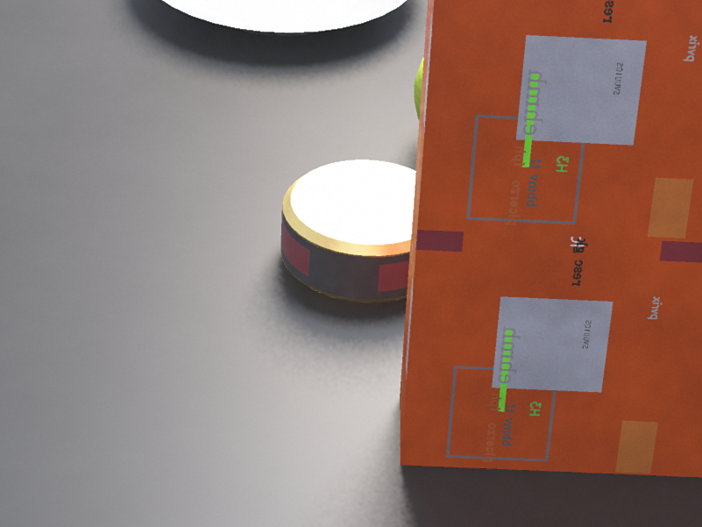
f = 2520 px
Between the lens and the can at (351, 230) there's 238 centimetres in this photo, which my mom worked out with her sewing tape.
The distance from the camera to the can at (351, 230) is 238 centimetres.
